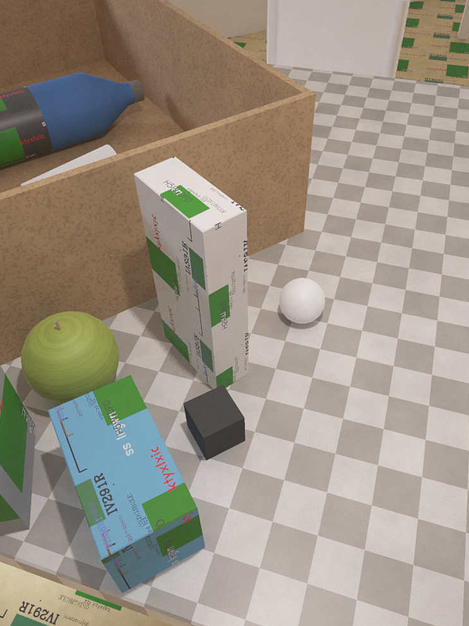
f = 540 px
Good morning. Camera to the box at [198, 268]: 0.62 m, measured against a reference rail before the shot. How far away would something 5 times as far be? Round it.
3.1 m
